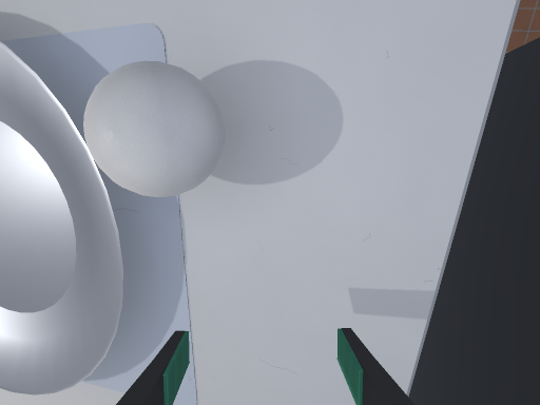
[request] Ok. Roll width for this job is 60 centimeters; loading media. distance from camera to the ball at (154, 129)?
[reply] ~11.5 centimeters
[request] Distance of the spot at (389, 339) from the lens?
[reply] ~17 centimeters
